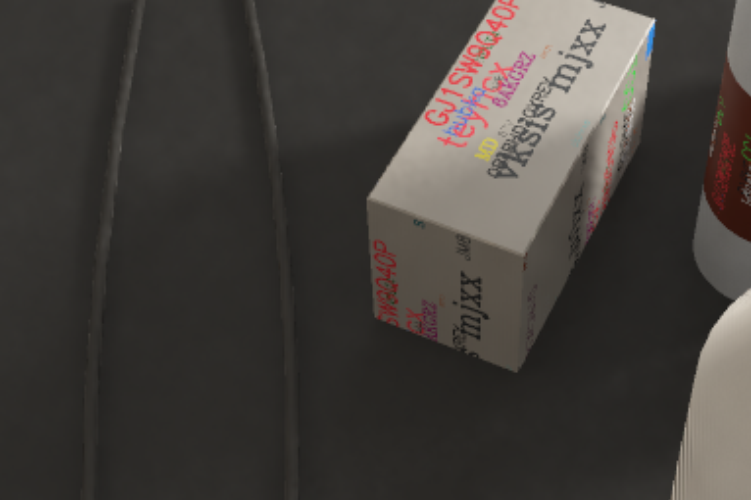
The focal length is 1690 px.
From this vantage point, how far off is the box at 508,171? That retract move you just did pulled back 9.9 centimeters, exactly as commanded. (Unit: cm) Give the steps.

Real size ≈ 15.2 cm
Endpoints: (417, 333), (593, 0)
Apparent size = √((593 − 417)² + (333 − 0)²) = 377 px
Depth = focal length × real size ÷ apparent size = 1690 × 15.2 ÷ 377 = 68.1 cm
